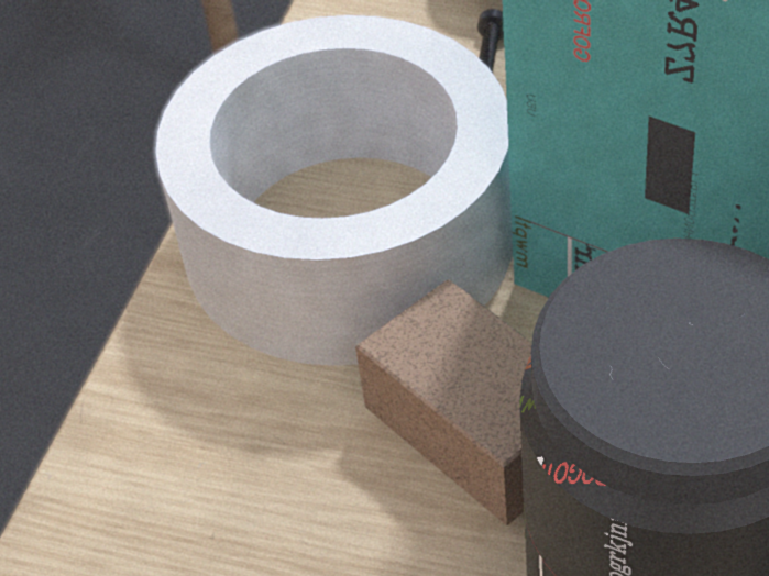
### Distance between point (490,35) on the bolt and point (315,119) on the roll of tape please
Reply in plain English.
Straight-line distance, point (490,35) on the bolt to point (315,119) on the roll of tape: 0.08m.

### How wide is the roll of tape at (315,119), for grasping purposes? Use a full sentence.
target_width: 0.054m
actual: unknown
The true width of the roll of tape at (315,119) is 0.103m.

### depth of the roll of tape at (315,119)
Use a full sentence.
The distance between the lens and the roll of tape at (315,119) is 0.545m.

